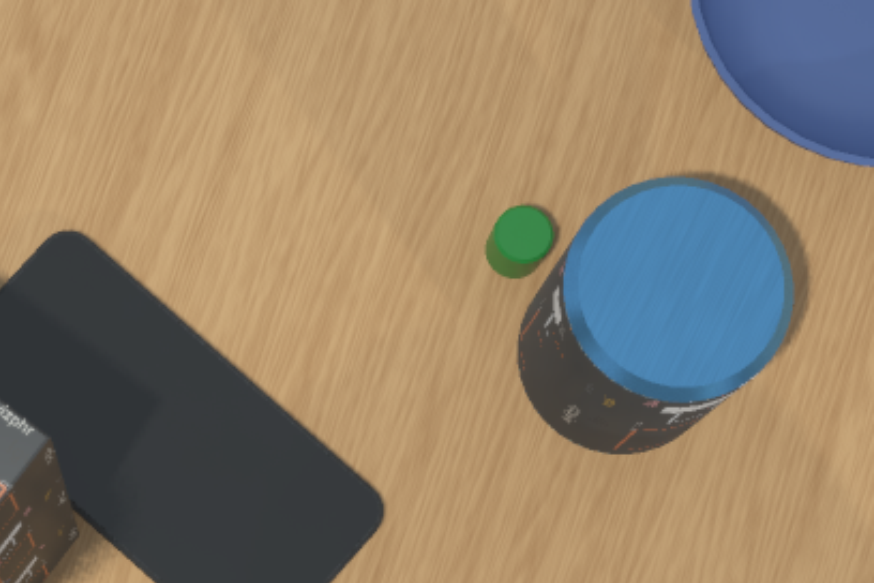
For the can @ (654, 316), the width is 2.8 inches.
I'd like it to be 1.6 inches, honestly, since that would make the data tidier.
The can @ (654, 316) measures 2.8 inches across.
